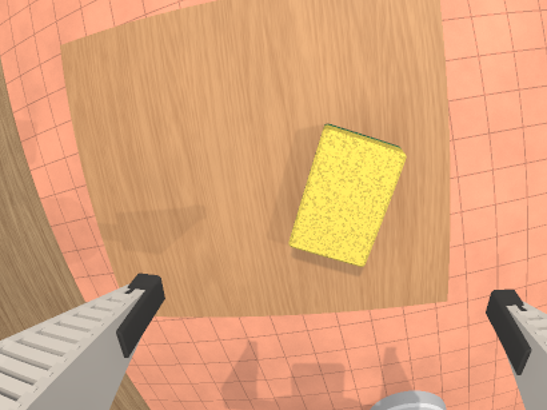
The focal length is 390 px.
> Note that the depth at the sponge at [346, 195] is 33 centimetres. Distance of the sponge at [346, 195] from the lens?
33 centimetres
